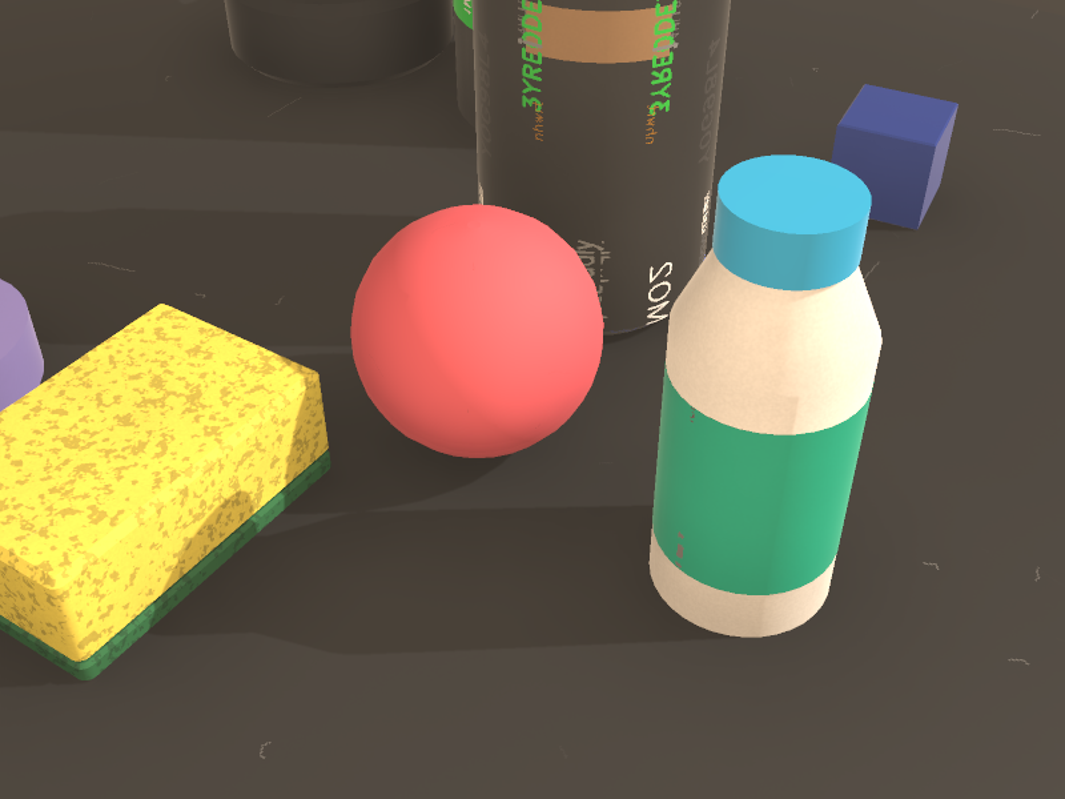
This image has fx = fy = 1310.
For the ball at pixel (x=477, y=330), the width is 6.4 cm.
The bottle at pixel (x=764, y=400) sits 26.5 cm from the camera.
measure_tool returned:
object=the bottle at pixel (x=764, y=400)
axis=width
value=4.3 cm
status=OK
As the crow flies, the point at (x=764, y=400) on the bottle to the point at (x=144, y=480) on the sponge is 14.3 cm.
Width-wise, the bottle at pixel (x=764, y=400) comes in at 4.3 cm.
